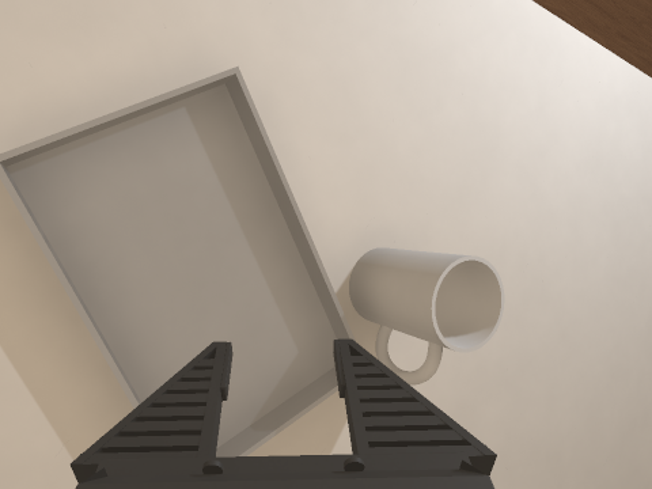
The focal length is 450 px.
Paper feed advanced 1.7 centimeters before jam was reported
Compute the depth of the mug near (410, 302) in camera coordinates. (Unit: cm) 32.3 cm
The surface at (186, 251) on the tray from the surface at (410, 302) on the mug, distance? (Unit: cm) 16.4 cm
